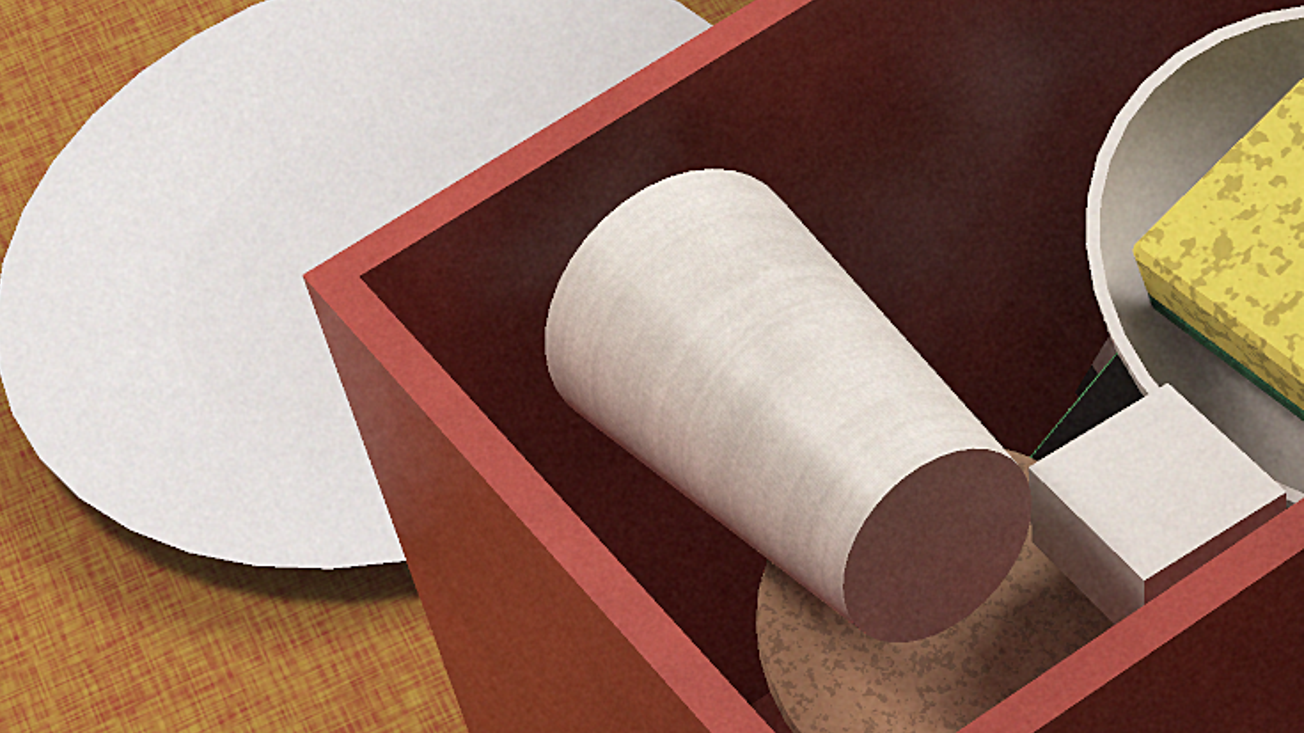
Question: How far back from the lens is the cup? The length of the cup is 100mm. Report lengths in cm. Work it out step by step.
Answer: Physical size ≈ 10.0 cm (from the question)
Edge pixels: (597, 225), (979, 606)
Size in pixels = √((979 - 597)² + (606 - 225)²) = 540 px
Focal length ≈ 3710 px
Depth = focal length · physical size / size in pixels = 3710 · 10.0 / 540 = 68.7 cm
